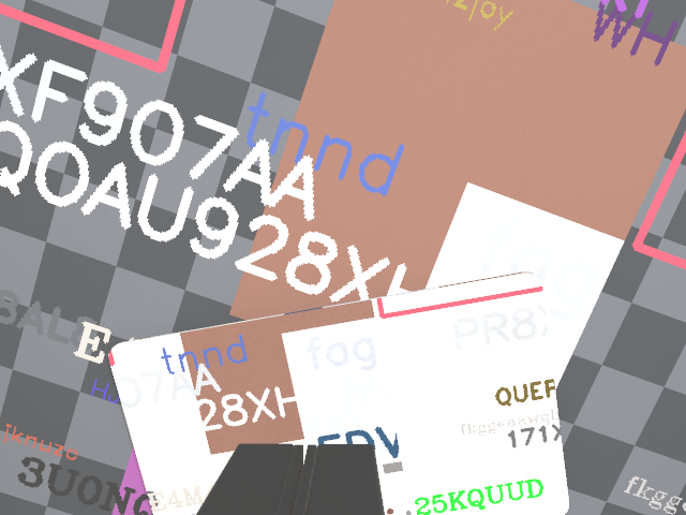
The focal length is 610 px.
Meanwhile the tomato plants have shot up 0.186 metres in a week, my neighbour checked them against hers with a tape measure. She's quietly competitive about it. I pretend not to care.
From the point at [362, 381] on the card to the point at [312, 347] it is 0.012 metres.
